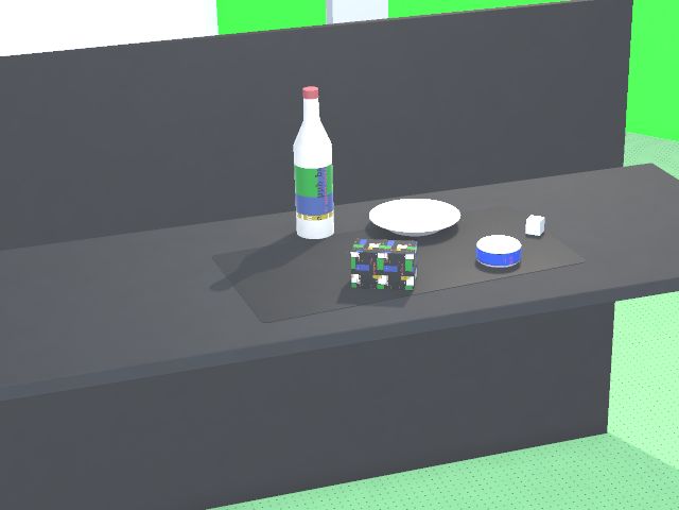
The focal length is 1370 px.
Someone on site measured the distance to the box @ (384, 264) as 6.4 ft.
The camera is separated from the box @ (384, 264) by 6.4 ft.
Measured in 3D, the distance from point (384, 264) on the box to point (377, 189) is 1.6 ft.
